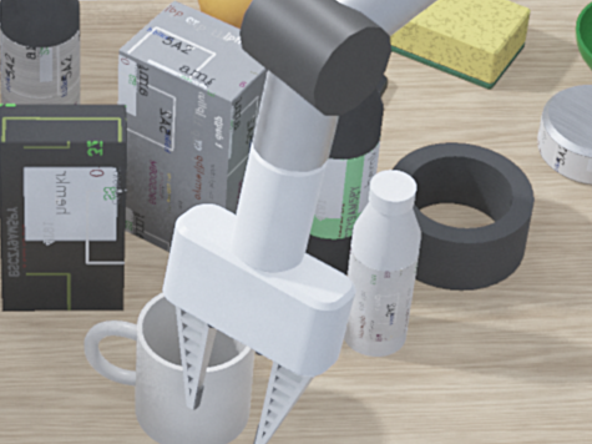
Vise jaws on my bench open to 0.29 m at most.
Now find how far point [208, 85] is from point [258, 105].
0.05 m
